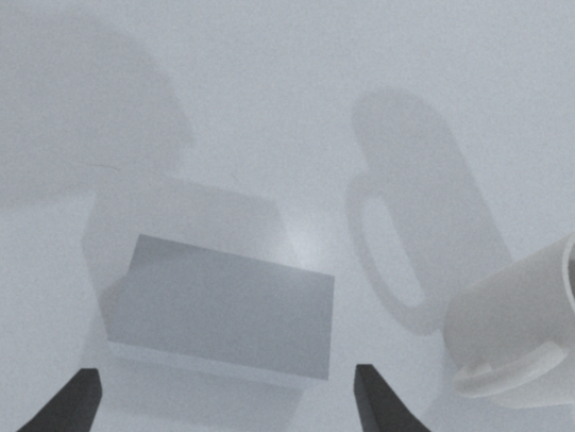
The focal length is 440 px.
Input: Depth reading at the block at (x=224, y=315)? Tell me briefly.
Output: Around 213 millimeters.
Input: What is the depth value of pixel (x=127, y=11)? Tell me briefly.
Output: Around 346 millimeters.
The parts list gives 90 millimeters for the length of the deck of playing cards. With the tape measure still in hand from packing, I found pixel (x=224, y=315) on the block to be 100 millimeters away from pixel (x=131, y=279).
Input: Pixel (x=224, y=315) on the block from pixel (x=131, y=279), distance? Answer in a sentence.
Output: That's given as 100 millimeters.
